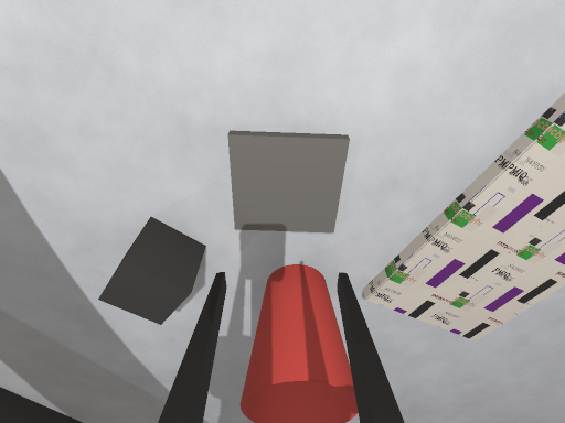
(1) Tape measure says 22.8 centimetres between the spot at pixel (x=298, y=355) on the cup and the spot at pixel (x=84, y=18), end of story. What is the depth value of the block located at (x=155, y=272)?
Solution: 21.1 centimetres
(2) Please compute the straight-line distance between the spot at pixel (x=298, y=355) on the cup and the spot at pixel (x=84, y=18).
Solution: 22.8 centimetres
